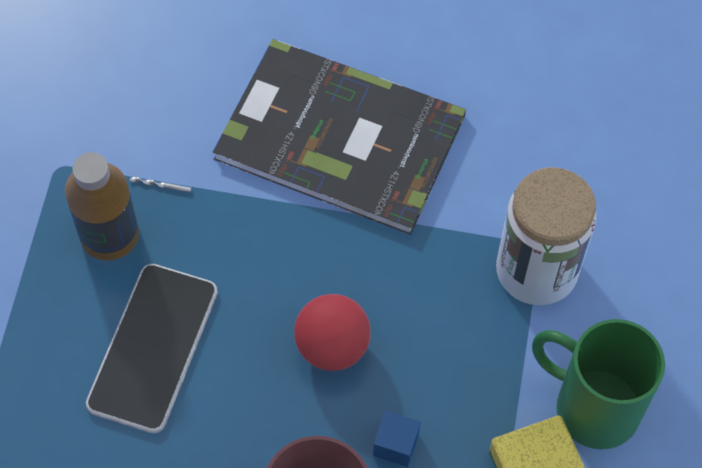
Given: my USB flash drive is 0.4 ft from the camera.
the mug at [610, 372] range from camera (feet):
4.6
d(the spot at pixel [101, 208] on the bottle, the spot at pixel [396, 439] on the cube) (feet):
1.1
